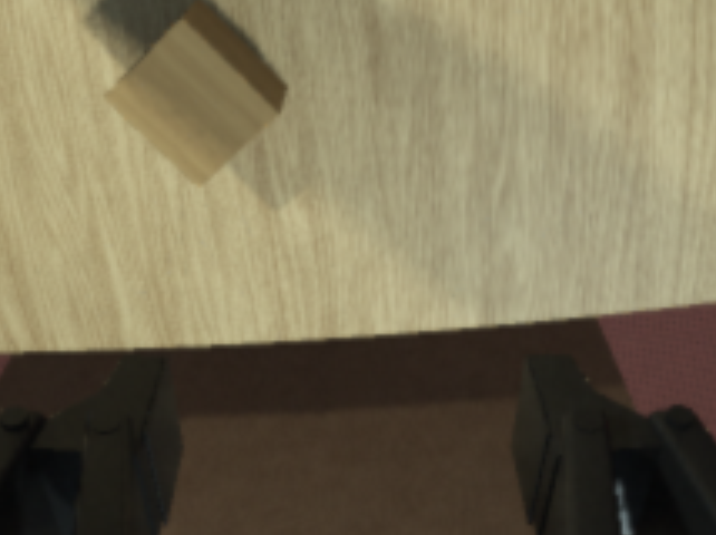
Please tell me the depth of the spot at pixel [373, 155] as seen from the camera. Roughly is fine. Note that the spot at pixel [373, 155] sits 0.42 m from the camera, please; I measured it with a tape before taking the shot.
0.42 m.
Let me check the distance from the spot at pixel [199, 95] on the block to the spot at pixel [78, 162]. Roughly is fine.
0.1 m.
